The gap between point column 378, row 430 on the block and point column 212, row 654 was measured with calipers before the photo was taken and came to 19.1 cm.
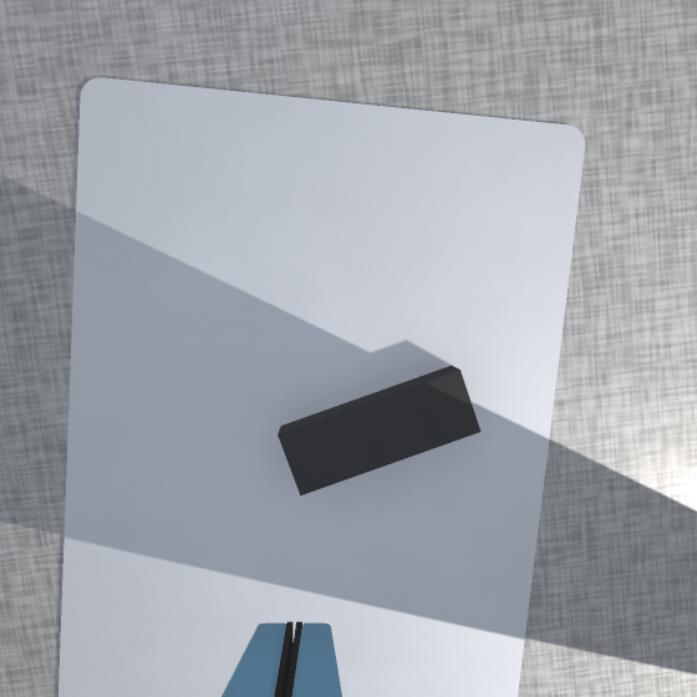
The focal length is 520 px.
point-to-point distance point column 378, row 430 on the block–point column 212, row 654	19.1 cm.
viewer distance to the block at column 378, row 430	31.3 cm.
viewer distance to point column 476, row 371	33.5 cm.
